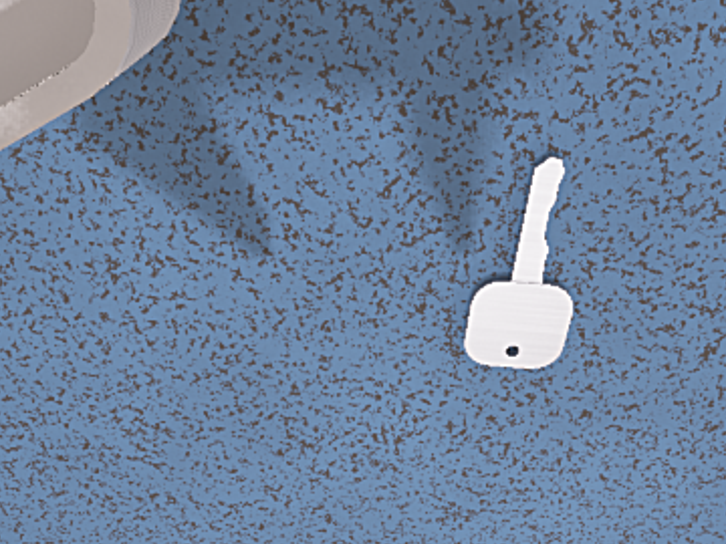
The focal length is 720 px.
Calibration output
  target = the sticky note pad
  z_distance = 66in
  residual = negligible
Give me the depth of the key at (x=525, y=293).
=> about 7.3in
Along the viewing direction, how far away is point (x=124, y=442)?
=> about 8.7in
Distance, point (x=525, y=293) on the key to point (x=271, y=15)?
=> about 3.6in
